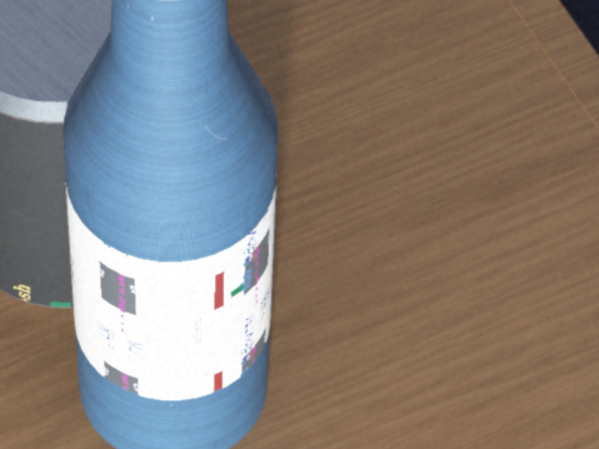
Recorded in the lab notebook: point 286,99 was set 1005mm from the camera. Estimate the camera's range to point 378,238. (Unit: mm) 974 mm
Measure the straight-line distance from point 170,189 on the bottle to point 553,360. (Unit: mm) 194 mm
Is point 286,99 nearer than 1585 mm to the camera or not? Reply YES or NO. YES
